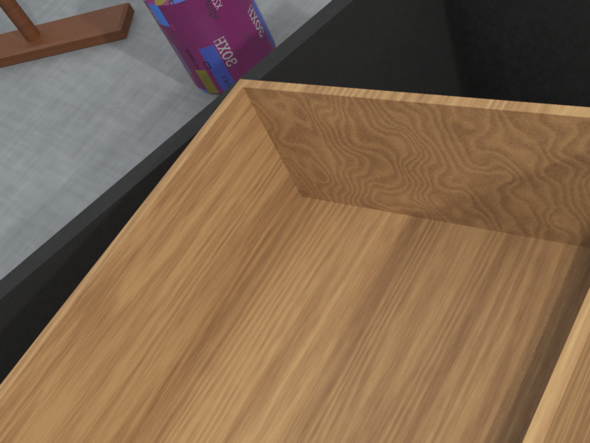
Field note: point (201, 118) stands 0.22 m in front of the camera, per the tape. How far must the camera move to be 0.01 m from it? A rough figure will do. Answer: 0.21 m
